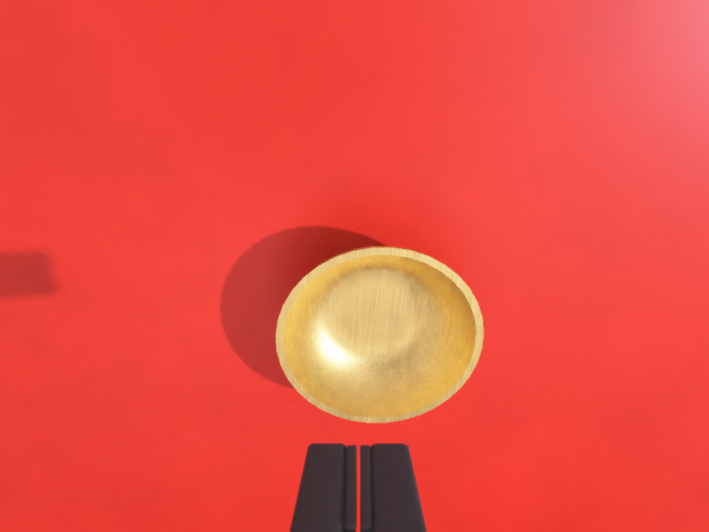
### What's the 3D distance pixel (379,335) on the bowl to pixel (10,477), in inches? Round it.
8 in

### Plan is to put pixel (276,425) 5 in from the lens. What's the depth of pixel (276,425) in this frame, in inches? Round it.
11 in

